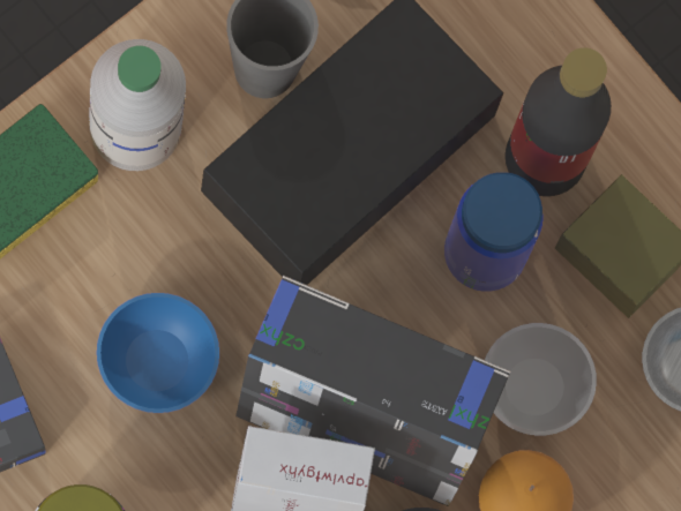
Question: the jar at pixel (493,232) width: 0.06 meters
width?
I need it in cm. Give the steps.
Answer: Actual size = 6.0 cm, as given
So the width is 6.0 cm.
